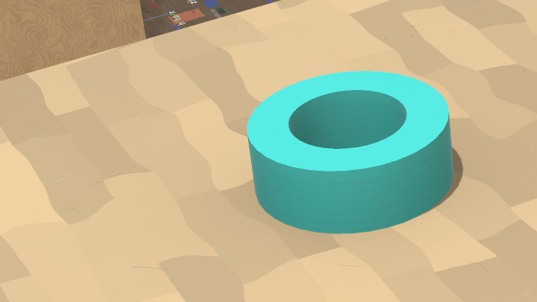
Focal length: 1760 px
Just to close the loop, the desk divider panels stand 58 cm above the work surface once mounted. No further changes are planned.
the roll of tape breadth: 5 cm.
